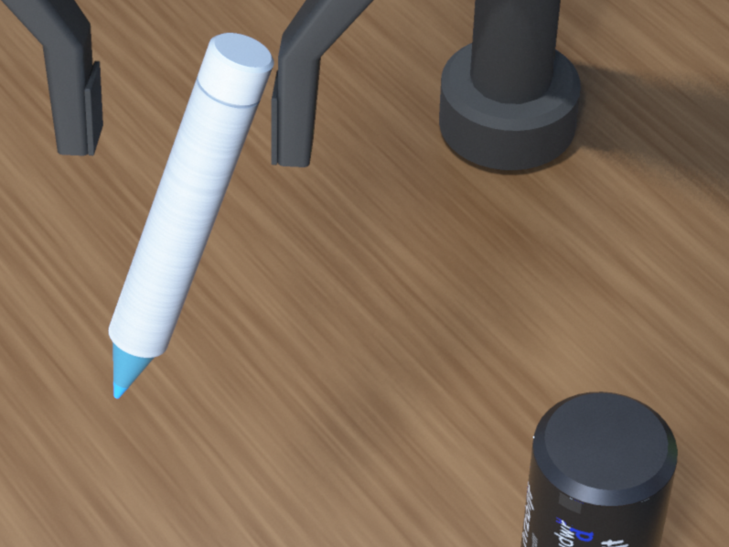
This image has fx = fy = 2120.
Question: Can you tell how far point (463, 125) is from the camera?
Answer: I'd estimate 104.7 cm.

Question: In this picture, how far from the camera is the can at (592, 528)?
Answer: The camera is 77.2 cm from the can at (592, 528).

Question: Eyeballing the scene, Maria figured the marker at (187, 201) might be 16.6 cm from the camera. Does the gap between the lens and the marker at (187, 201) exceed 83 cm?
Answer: no

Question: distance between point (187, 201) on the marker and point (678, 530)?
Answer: 44.4 cm

